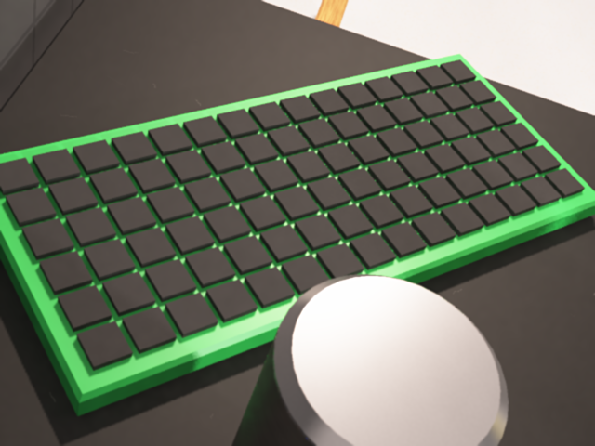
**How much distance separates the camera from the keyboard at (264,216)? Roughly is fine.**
It's roughly 16 inches from the lens.

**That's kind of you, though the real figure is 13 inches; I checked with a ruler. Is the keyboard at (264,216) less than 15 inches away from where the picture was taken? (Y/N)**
Y

